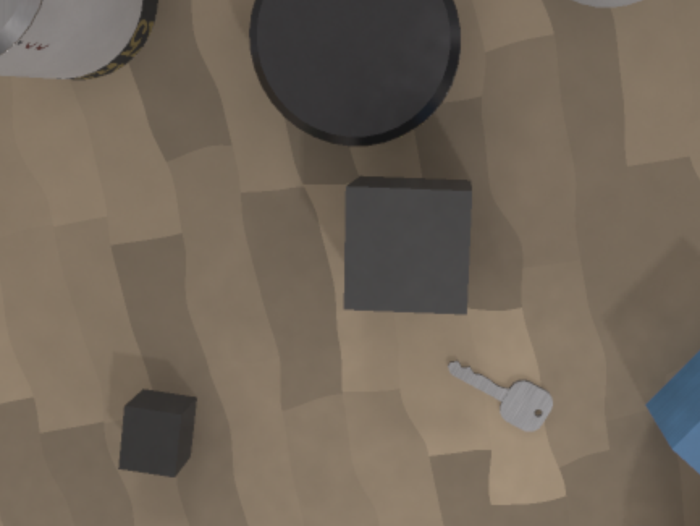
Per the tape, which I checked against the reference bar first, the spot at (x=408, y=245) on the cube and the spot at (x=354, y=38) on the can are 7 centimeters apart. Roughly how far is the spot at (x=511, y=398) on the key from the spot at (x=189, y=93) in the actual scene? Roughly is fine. Straight line: 17 centimeters.
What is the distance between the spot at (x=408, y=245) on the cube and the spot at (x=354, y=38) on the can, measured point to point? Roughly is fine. It's 7 centimeters, as stated.
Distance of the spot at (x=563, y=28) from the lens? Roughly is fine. The camera is 31 centimeters from the spot at (x=563, y=28).
